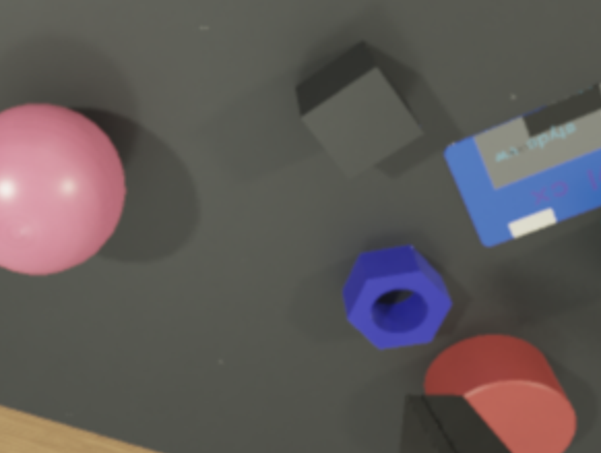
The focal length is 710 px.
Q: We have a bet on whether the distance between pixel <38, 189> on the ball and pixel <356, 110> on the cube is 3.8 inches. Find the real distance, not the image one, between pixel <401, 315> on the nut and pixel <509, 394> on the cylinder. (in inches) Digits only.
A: 2.2
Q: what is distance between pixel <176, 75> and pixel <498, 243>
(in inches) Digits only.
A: 6.3
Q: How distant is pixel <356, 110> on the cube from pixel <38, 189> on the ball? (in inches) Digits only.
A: 4.6
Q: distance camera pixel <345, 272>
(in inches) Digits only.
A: 13.3
